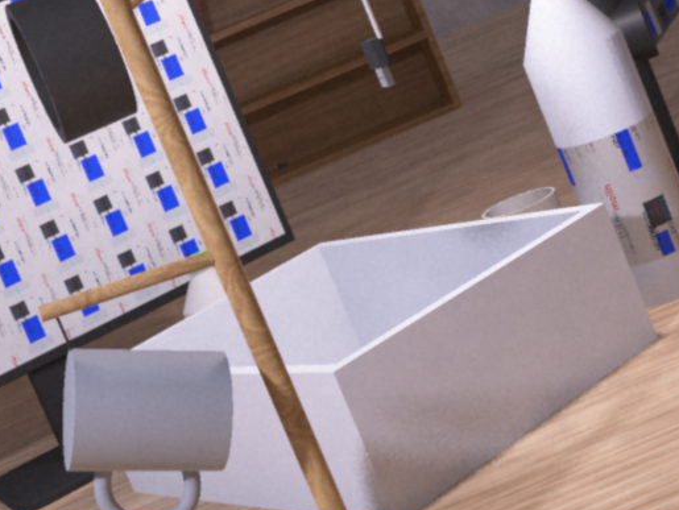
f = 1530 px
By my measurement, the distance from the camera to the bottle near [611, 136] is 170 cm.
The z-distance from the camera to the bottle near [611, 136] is 170 cm.
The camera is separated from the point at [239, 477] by 162.4 cm.
